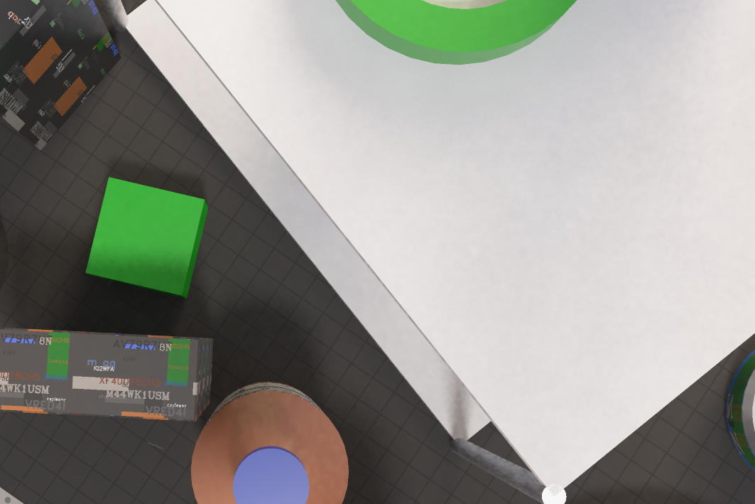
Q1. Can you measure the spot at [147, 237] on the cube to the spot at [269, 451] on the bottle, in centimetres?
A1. About 20.7 centimetres

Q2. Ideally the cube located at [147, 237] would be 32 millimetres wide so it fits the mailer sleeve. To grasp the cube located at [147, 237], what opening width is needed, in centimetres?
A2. About 5.3 centimetres

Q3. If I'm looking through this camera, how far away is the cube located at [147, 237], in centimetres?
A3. About 74.3 centimetres

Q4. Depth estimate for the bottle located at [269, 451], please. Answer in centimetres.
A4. About 56.4 centimetres

